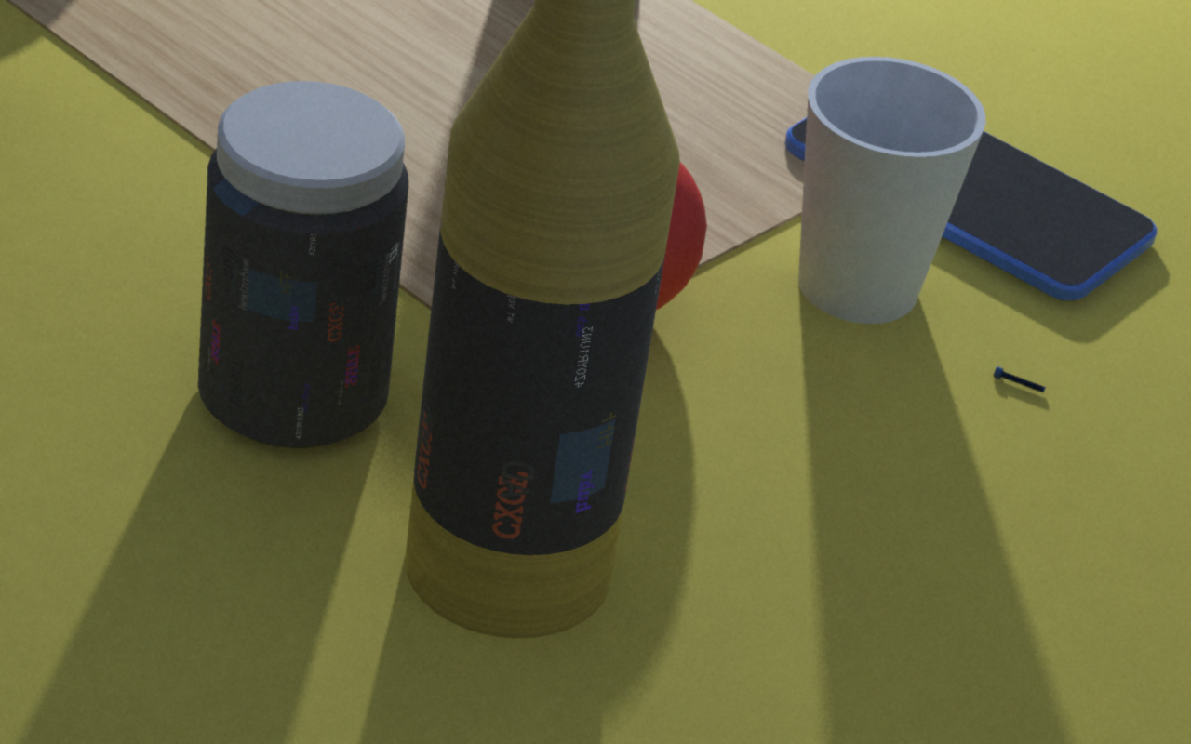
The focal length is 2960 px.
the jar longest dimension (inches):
5.4
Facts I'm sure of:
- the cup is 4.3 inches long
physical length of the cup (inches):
4.3
